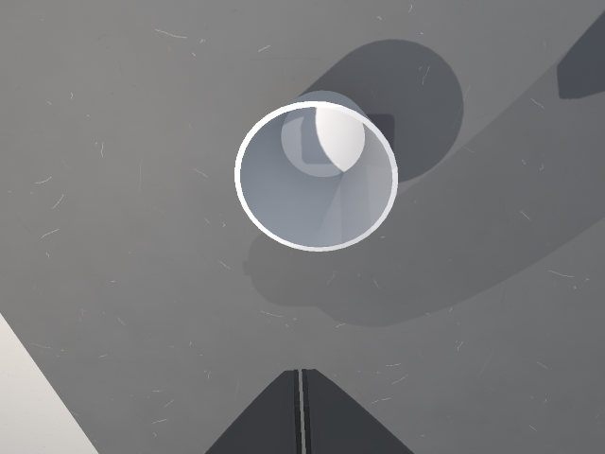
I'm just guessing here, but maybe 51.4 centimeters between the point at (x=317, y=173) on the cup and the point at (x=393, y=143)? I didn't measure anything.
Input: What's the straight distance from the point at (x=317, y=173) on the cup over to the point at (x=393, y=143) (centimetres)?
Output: Going straight from the point at (x=317, y=173) on the cup to the point at (x=393, y=143) covers 5.8 centimeters.
